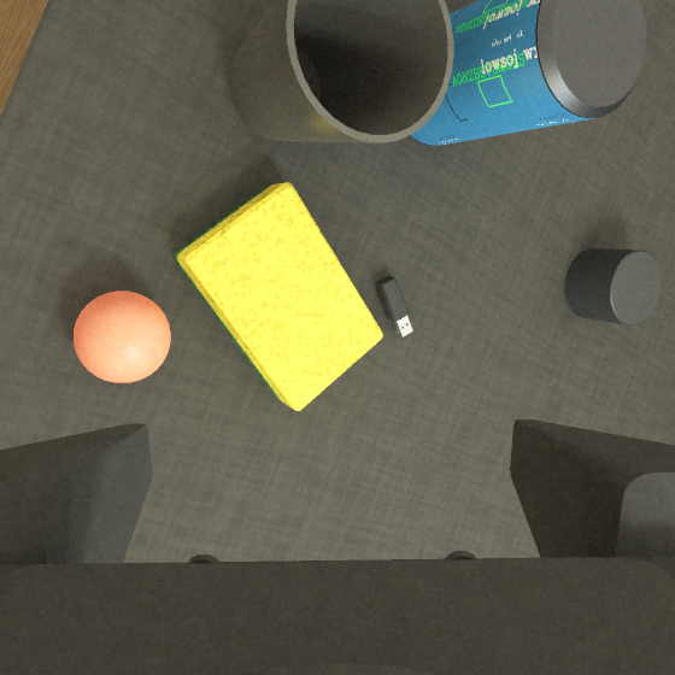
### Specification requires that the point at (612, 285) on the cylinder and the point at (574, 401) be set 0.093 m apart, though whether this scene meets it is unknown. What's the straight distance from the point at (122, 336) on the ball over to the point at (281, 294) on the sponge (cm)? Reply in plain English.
I'd say 8.4 centimetres.

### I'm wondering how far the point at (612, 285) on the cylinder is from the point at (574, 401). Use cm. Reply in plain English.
~10.3 centimetres

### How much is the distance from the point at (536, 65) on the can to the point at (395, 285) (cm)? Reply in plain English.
Roughly 14.4 centimetres in a straight line.

